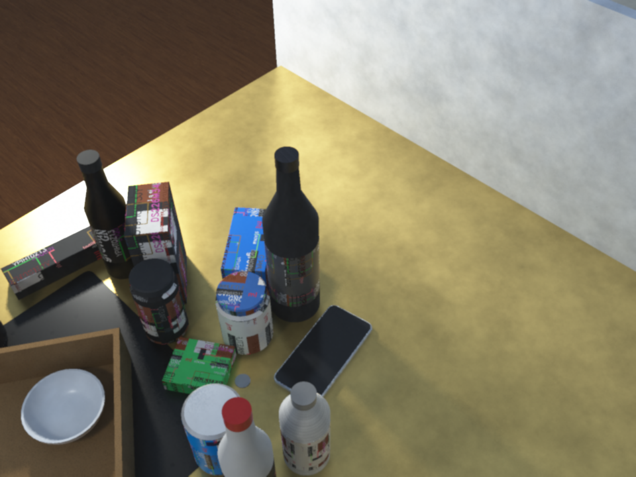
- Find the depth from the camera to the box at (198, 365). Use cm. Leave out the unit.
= 95.8
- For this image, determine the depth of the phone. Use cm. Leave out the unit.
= 99.2
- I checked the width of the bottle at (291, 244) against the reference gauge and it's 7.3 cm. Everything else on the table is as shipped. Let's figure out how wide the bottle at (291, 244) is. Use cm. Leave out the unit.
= 7.3
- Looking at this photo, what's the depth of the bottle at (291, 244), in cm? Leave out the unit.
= 90.5
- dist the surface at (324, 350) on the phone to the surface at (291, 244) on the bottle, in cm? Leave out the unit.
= 18.5
